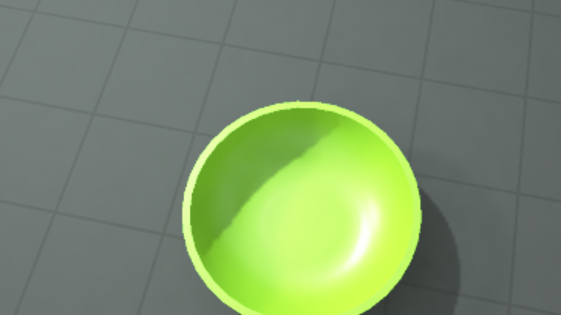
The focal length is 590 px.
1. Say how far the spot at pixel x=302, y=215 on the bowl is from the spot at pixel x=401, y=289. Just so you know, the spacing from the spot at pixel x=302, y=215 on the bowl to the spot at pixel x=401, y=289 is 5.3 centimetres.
5.3 centimetres
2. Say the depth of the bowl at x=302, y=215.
25.9 centimetres
